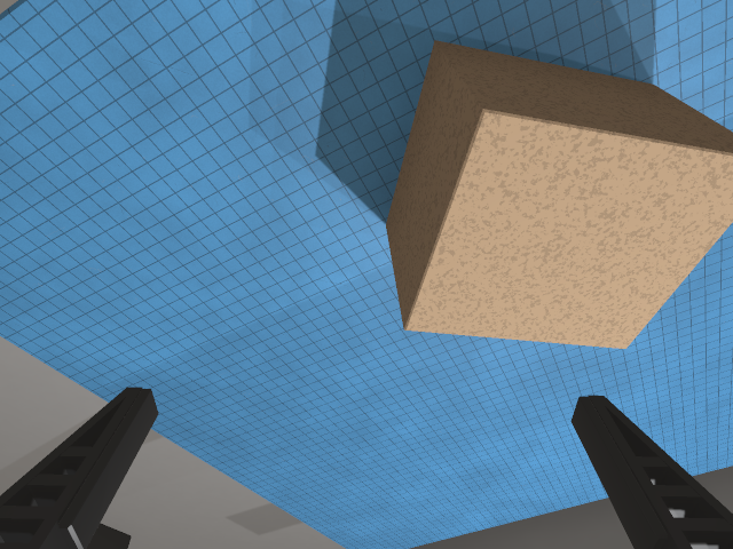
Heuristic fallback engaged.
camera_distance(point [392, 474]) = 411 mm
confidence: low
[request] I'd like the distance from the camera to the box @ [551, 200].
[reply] Around 178 mm.
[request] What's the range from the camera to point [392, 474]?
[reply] Around 512 mm.
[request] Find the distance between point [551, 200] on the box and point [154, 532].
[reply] Around 2690 mm.
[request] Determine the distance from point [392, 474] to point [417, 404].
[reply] Around 136 mm.
